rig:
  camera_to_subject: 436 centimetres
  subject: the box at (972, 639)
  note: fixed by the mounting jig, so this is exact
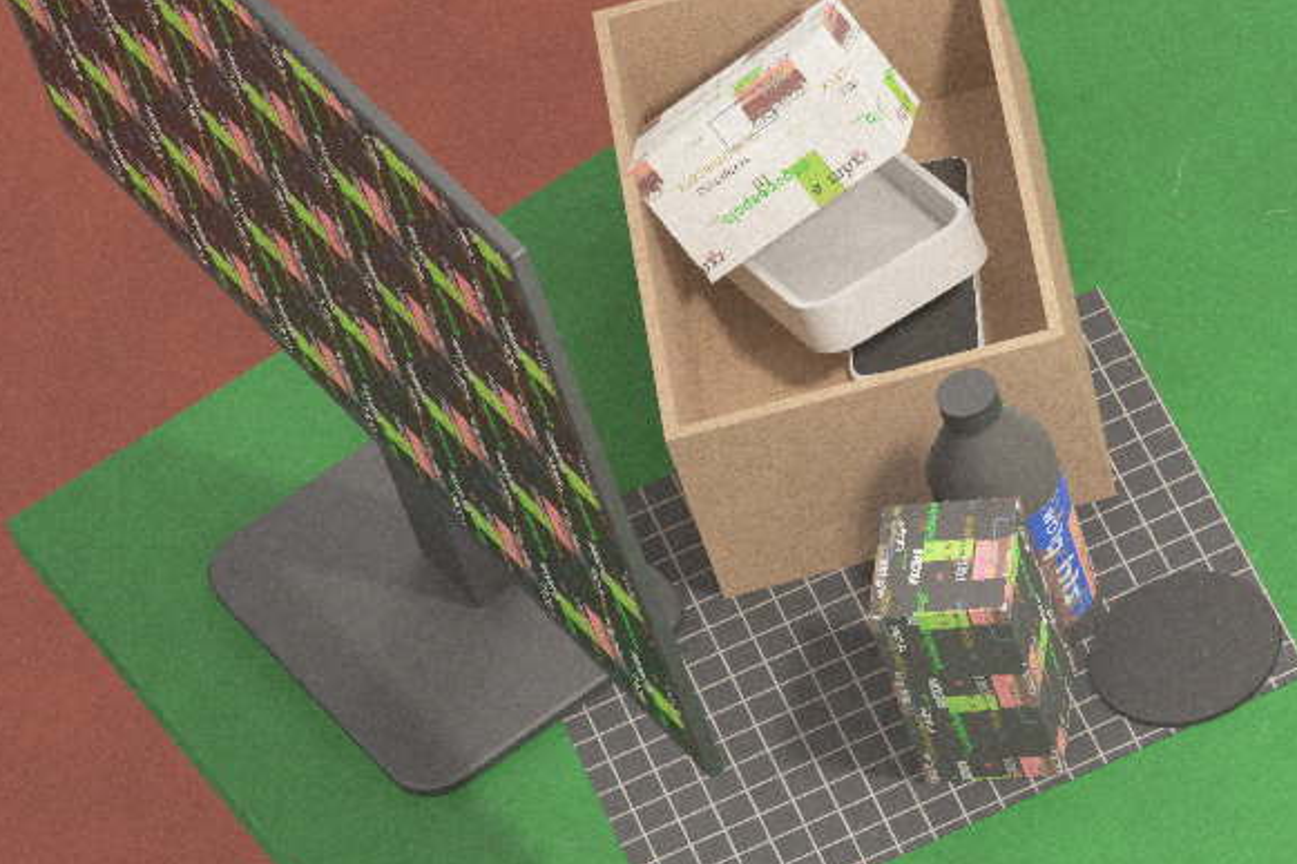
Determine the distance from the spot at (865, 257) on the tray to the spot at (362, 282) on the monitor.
35 centimetres
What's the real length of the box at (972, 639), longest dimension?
13 centimetres
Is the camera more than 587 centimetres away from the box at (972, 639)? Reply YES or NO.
NO
